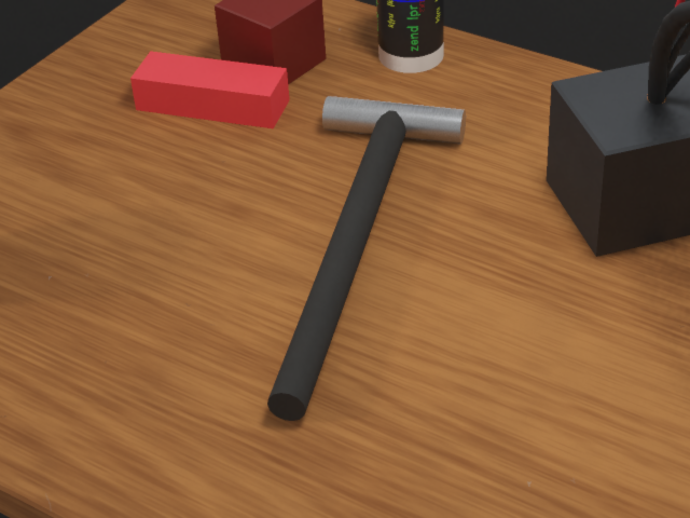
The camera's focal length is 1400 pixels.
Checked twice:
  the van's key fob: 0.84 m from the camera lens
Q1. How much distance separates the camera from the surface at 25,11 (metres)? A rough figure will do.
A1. Maybe 2.61 m.

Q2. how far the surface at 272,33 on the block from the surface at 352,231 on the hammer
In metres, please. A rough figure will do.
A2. I'd say 0.23 m.

